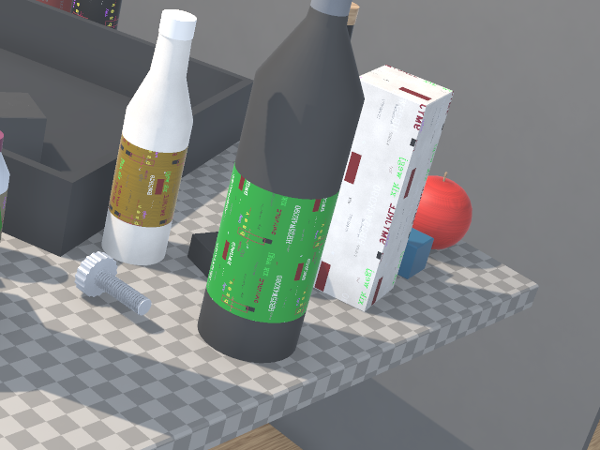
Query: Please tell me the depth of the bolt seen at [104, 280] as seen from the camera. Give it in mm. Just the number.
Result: 1005
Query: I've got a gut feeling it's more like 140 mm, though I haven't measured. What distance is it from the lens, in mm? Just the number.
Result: 1005
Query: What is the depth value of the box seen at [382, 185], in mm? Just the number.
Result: 1061
